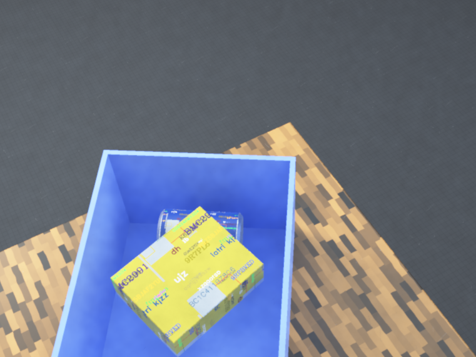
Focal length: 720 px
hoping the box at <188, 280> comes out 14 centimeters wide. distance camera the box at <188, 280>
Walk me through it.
Real span ≈ 14.7 cm
Endpoints: (141, 319), (233, 237)
Span in pixels = √((233 − 141)² + (319 − 237)²) = 123 px
Depth = focal length × real span / span in pixels = 720 × 14.7 / 123 = 86.0 cm
